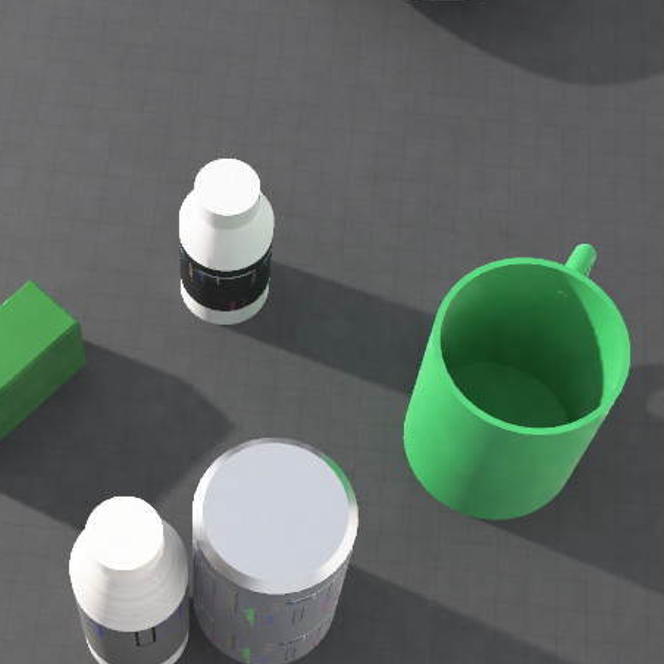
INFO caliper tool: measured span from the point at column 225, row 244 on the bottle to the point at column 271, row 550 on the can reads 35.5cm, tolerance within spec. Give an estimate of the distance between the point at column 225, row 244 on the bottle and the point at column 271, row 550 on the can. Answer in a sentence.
That's given as 35.5cm.
